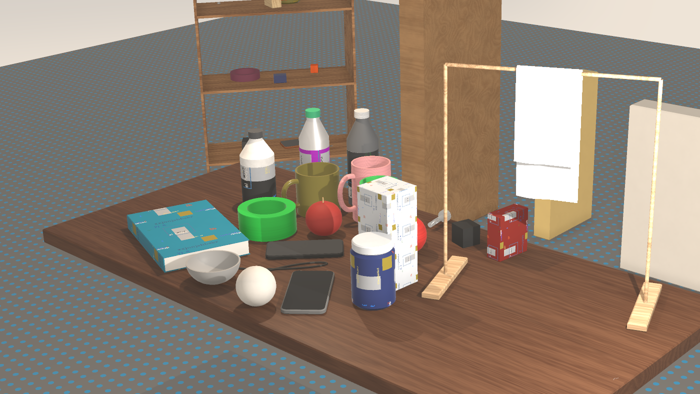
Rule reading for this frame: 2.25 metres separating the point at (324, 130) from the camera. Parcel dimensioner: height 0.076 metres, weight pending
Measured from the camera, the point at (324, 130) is 2.25 metres away.
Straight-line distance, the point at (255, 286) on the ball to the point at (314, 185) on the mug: 0.41 metres.
